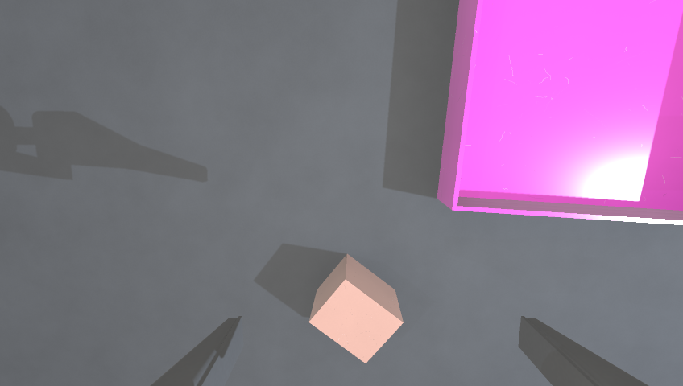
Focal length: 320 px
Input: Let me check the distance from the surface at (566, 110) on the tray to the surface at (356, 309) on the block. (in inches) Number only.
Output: 7.6
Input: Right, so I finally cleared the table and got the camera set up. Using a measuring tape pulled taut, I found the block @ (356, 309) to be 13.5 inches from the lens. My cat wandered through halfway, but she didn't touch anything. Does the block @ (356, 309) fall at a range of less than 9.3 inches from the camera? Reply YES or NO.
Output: NO
